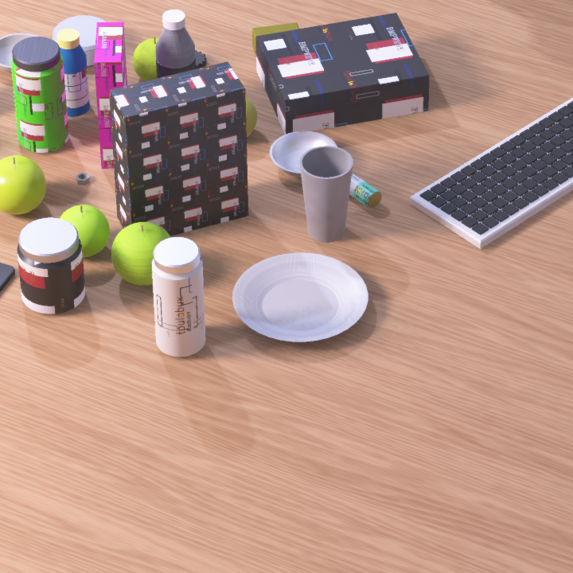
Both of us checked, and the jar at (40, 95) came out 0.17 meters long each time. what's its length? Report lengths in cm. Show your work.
Physical span ~ 17.0 cm (from the question)
Answer: 17.0 cm
